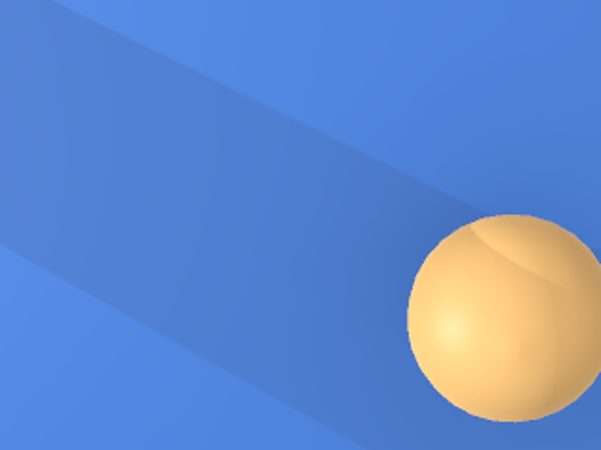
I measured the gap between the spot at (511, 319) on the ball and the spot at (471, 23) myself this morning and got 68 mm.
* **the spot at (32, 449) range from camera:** 288 mm
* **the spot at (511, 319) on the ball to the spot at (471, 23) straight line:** 68 mm
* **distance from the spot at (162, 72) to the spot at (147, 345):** 62 mm
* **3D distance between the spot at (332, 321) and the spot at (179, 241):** 38 mm
